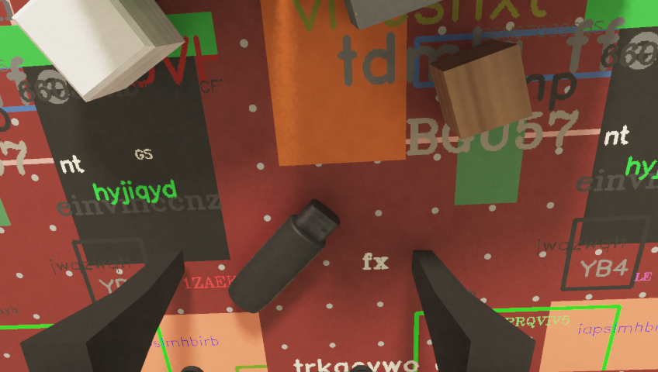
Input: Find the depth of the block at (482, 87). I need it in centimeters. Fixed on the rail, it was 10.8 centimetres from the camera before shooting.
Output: It's 10.8 centimetres.
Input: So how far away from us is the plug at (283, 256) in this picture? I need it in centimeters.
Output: That's 13.6 centimetres.
